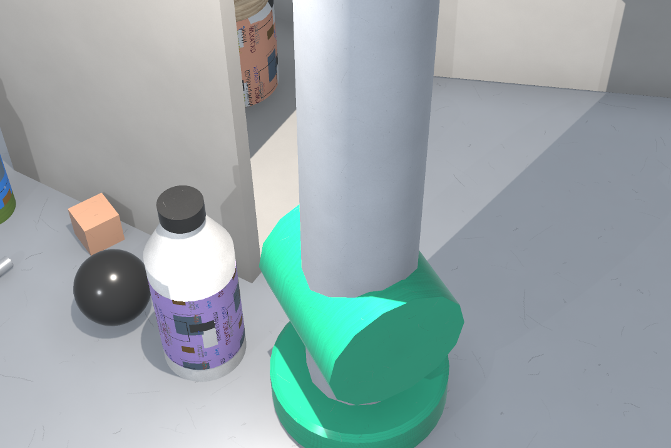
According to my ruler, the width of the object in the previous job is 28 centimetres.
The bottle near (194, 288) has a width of 5.8 centimetres.
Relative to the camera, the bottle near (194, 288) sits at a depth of 71 centimetres.
